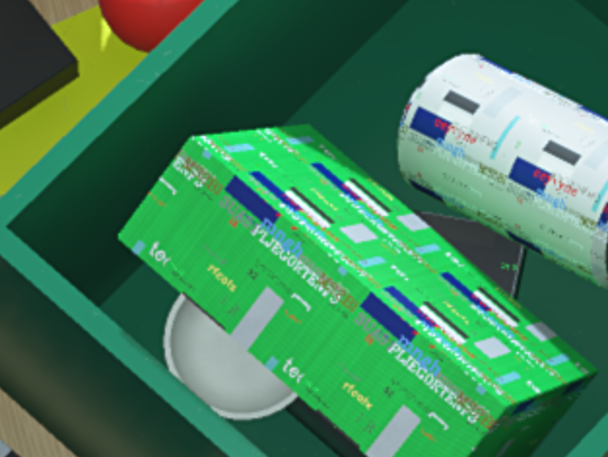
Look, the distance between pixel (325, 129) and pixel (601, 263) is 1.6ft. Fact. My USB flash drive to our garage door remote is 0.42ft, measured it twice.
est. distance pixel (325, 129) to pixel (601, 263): 1.6ft
